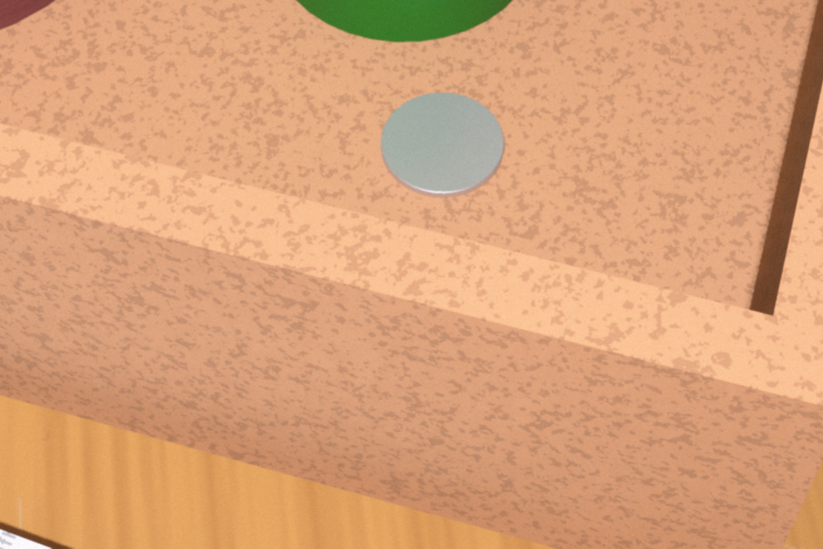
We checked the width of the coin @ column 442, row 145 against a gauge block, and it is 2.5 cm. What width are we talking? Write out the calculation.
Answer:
Physical size = 2.5 cm (your figure)
There's nothing to calculate: the width is 2.5 cm.
